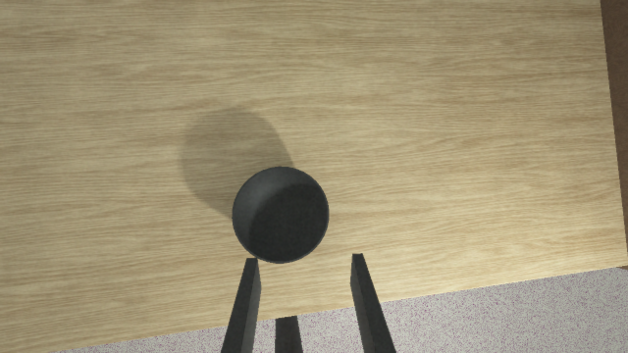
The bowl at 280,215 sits 0.46m from the camera.
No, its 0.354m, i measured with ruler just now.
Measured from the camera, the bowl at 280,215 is 0.354m away.
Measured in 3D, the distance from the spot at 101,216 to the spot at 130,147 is 0.087m.
